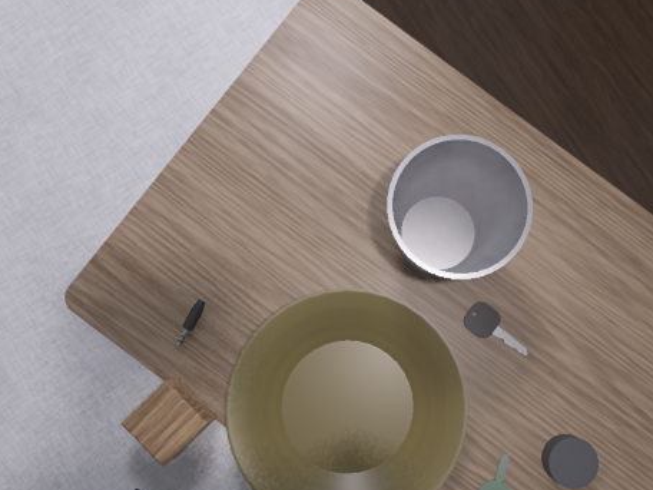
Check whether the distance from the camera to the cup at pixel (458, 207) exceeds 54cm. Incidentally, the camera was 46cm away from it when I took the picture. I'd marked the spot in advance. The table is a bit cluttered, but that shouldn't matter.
nope
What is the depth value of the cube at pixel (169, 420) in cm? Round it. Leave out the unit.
41
